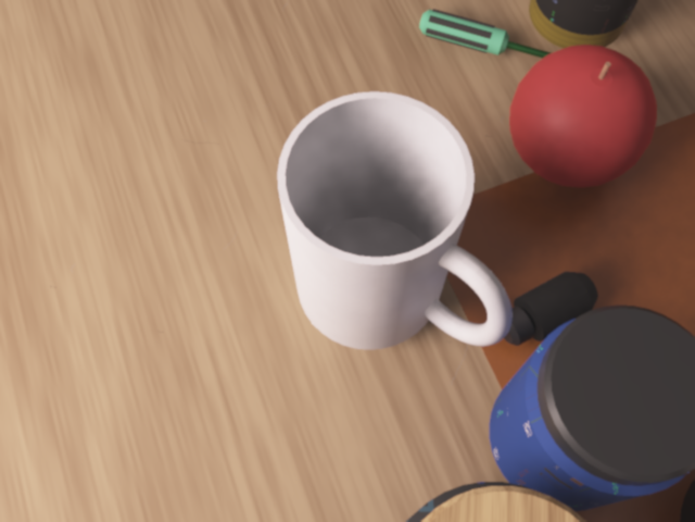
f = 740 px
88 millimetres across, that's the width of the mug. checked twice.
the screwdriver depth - 509 millimetres.
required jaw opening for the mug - 88 millimetres.
